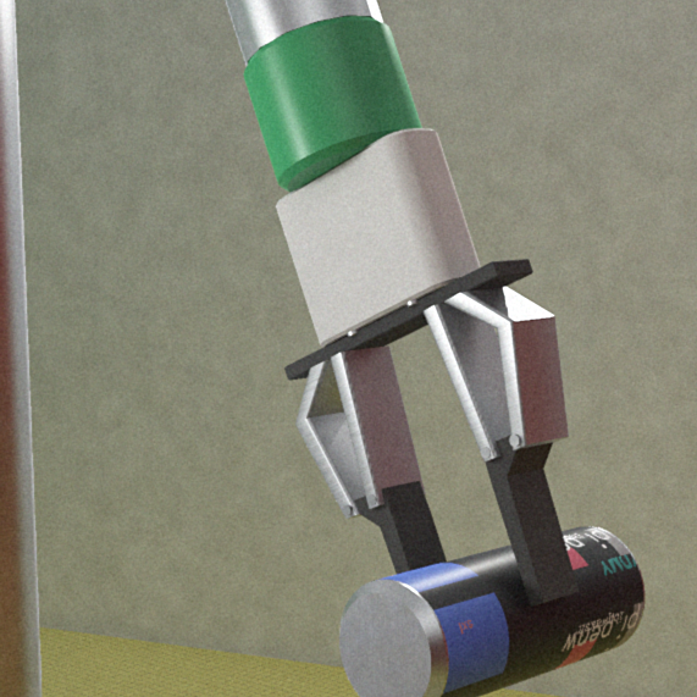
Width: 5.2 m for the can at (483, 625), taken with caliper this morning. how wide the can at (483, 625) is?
Roughly 5.2 centimeters. The 5.2 m figure must have the wrong number or unit.
